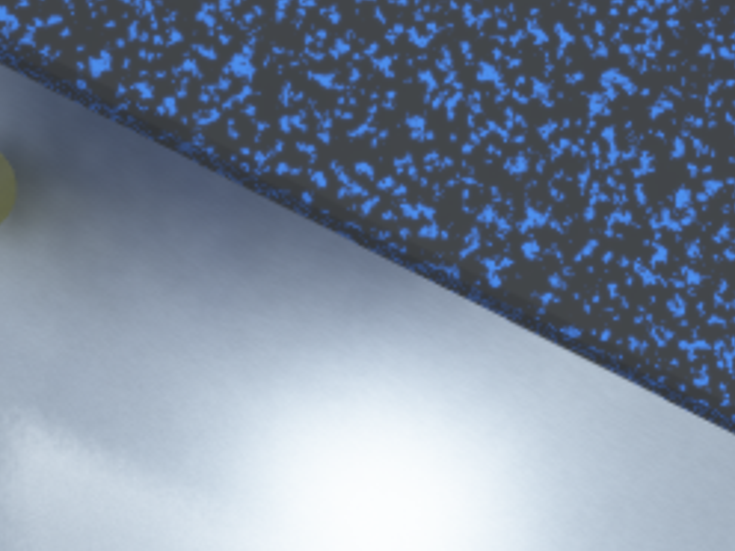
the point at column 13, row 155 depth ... 1093 mm.
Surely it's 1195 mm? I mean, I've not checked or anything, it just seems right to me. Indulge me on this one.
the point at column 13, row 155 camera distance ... 1093 mm.
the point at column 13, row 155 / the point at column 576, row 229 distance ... 965 mm.
